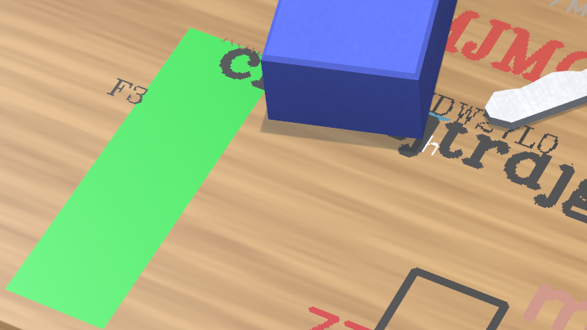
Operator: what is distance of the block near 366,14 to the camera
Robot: 51.9 centimeters
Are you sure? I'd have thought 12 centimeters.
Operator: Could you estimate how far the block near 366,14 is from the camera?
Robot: 51.9 centimeters
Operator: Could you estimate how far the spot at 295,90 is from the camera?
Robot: 51.9 centimeters
